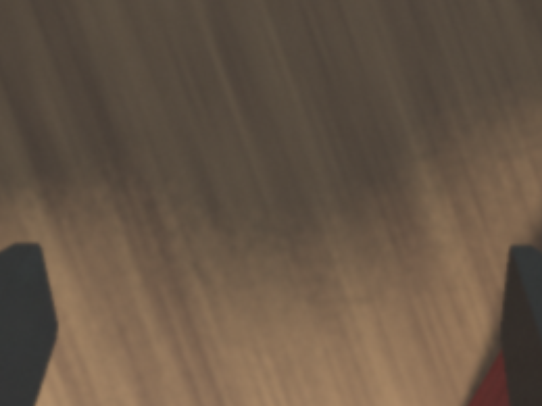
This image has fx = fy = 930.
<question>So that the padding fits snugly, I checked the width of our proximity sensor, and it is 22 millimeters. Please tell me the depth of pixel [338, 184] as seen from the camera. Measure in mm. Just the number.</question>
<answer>155</answer>
